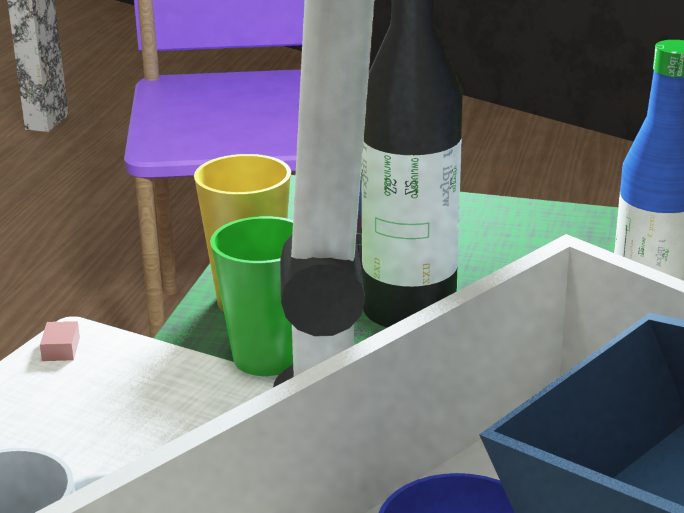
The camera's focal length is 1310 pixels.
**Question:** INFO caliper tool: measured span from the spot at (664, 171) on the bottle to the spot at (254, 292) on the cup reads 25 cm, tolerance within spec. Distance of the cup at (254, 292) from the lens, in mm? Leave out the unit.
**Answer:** 762

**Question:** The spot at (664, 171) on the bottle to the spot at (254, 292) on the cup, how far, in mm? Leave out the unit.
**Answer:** 250

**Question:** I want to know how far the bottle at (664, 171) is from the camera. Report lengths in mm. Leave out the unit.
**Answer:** 766

